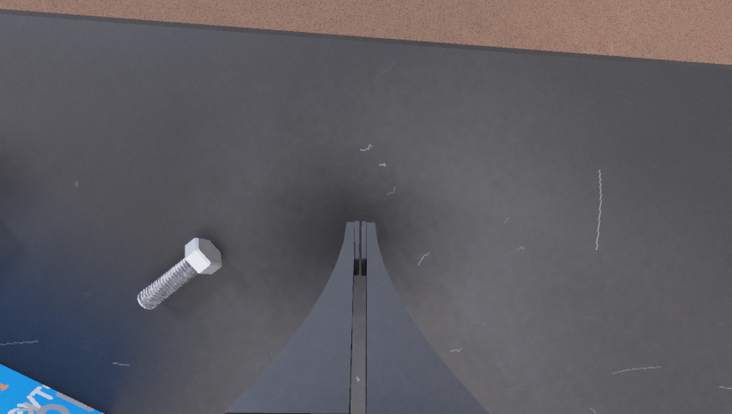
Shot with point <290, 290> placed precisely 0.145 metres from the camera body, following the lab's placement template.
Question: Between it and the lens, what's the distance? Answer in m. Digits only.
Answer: 0.145

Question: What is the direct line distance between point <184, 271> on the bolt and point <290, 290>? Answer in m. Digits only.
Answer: 0.036

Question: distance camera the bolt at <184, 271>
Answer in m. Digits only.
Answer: 0.132

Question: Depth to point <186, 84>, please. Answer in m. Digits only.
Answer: 0.128

